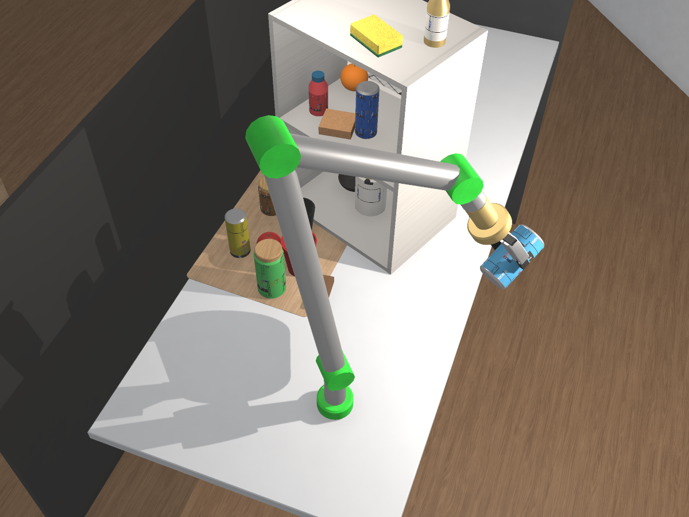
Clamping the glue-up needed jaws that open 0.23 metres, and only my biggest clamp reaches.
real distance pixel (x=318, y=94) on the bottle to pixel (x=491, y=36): 1.1 metres
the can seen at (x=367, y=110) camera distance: 1.8 metres
